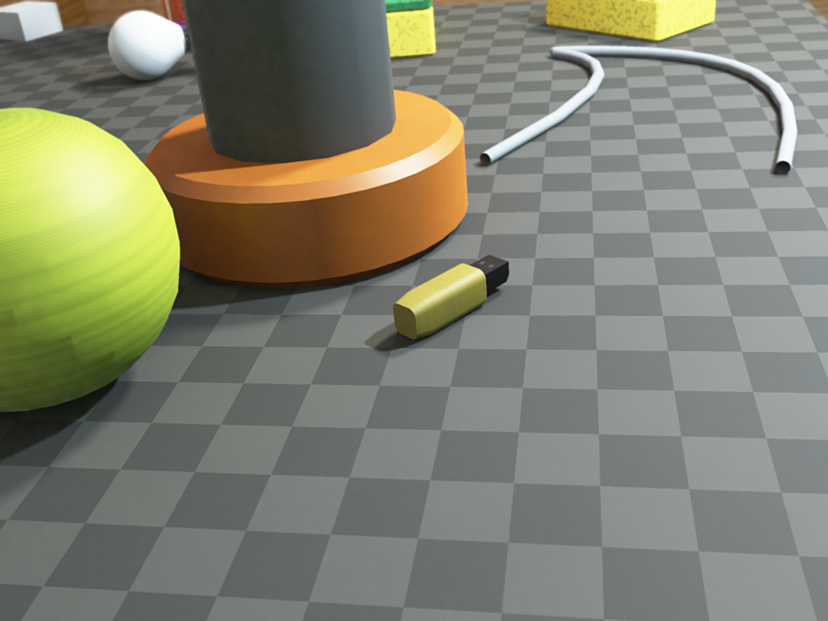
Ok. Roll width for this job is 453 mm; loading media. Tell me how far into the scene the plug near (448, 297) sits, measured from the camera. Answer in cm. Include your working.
Physical size ≈ 1.3 cm
Edges: (441, 274), (463, 315)
Size in pixels = √((463 − 441)² + (315 − 274)²) = 47 px
Focal length ≈ 940 px
Depth = focal length × physical size ÷ size in pixels = 940 × 1.3 ÷ 47 = 26.0 cm
